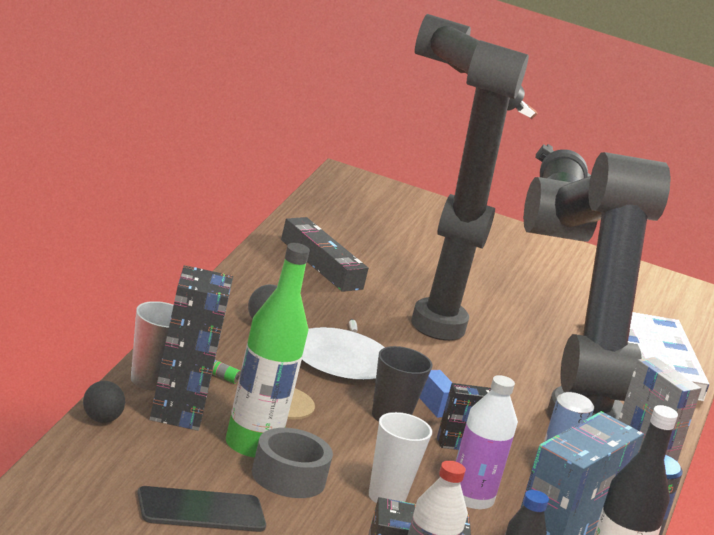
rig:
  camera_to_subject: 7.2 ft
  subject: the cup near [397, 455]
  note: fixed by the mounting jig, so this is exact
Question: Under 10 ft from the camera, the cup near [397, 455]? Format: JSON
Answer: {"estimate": true}

